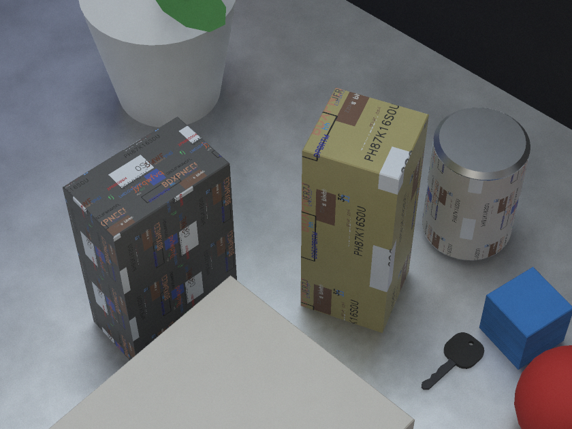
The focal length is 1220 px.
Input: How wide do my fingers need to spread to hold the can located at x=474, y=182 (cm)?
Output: 7.2
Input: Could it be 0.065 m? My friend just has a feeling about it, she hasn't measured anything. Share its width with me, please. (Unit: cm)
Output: 7.2
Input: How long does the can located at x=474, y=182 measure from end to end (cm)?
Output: 12.6
